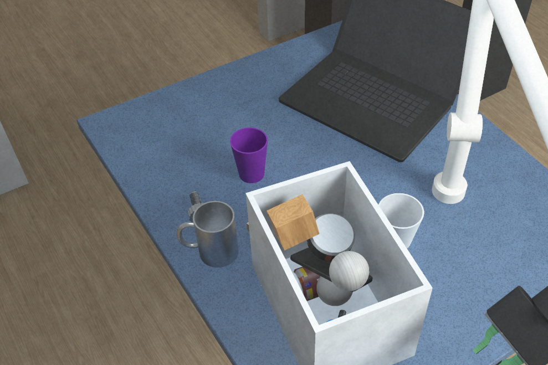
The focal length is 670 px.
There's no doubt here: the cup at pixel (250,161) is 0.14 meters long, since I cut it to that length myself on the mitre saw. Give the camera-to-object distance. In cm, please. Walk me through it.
Real span = 14.0 cm, as given
Edges: (248, 127), (248, 183)
Span in pixels = 183 - 127 = 56 px
Distance from the camera = focal length × real span / span in pixels = 670 × 14.0 / 56 = 167.5 cm
